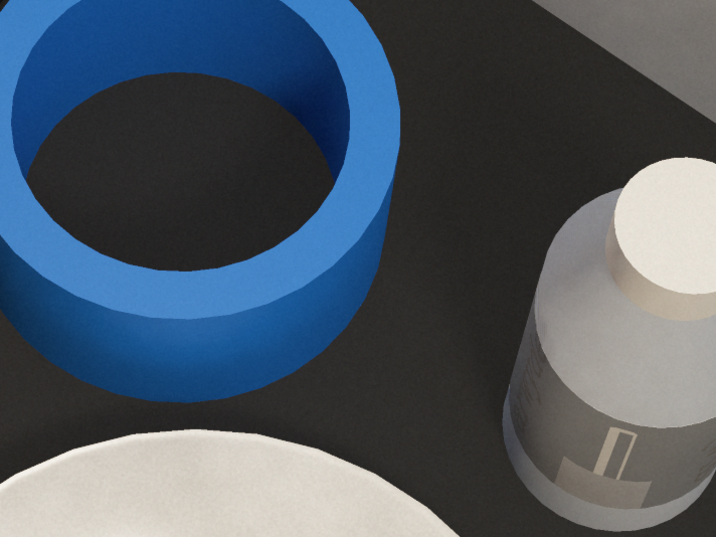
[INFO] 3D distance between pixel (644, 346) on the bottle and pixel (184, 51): 0.163 m.
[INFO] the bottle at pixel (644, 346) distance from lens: 0.575 m.
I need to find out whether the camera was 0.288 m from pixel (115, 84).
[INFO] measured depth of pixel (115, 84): 0.692 m.
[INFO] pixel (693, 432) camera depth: 0.599 m.
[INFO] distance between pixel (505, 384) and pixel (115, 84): 0.121 m.
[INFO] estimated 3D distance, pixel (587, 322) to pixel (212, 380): 0.106 m.
